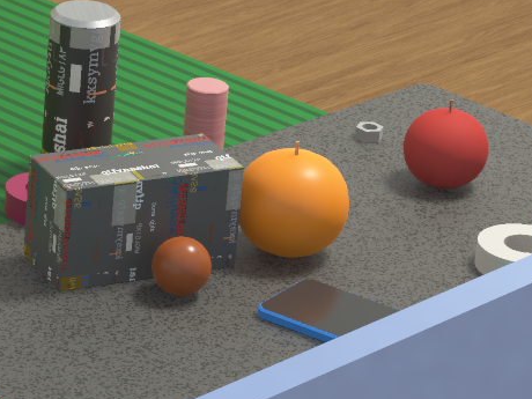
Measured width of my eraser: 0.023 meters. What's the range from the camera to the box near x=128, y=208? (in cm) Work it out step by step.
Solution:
Actual span ≈ 9.7 cm
Endpoints: (125, 144), (142, 278)
Span in pixels = √((142 − 125)² + (278 − 144)²) = 135 px
Focal length ≈ 3170 px
Distance = focal length × actual span ÷ span in pixels = 3170 × 9.7 ÷ 135 = 227.8 cm
